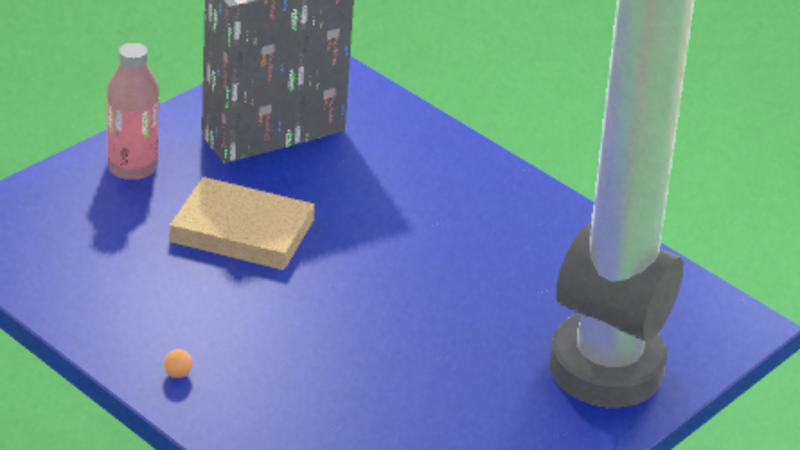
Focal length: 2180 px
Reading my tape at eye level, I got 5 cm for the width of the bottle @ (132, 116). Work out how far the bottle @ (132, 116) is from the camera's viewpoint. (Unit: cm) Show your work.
True size ≈ 5.0 cm (given)
Edges: (108, 111), (157, 111)
Size in the image = 157 - 108 = 49 px
Distance = focal length · true size / size in the image = 2180 · 5.0 / 49 = 222.4 cm
